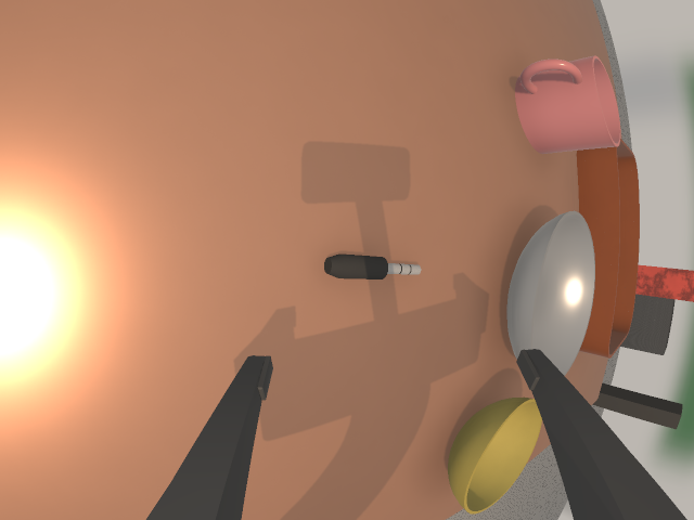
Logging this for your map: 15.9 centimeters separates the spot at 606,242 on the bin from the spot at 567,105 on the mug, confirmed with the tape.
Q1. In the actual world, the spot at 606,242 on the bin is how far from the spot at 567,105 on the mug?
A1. 15.9 centimeters

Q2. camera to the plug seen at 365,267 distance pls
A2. approx. 13.3 centimeters

